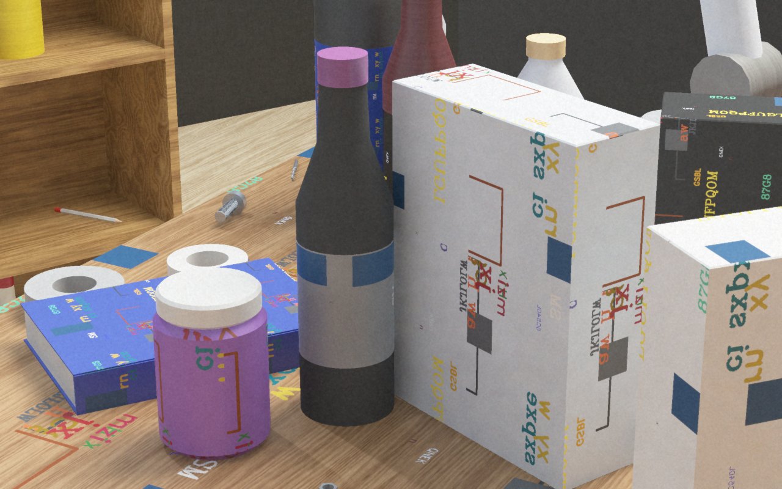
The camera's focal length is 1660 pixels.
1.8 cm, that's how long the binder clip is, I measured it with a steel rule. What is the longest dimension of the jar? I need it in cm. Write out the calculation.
Depth ≈ 99.2 cm
Opposite edges: (206, 267), (217, 460)
Size in the image = √((217 - 206)² + (460 - 267)²) = 193 px
True size = depth · size in the image / focal length = 99.2 · 193 / 1660 = 11.5 cm
